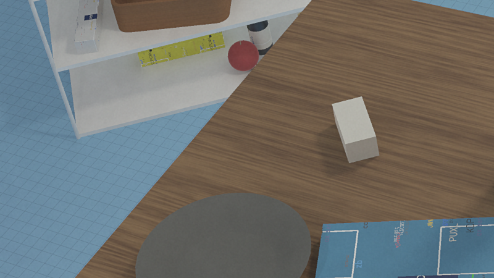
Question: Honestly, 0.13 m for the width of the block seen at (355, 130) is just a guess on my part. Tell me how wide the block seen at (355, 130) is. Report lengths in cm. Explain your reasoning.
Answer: Depth ≈ 190.2 cm
Edges: (339, 135), (371, 124)
Size in the image = sqrt((371 - 339)^2 + (135 - 124)^2) = 34 px
Focal length ≈ 1620 px
Actual size = depth * size in the image / focal length = 190.2 * 34 / 1620 = 4.0 cm
